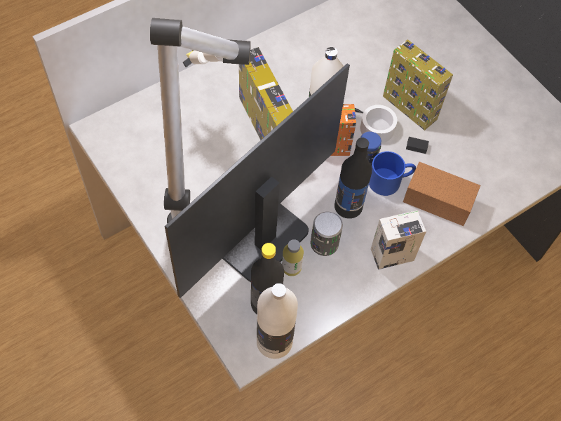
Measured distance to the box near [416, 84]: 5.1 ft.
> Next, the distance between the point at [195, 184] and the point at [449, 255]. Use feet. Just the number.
1.6
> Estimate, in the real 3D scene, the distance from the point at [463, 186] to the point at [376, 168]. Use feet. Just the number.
0.6
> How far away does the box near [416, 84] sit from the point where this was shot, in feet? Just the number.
5.1
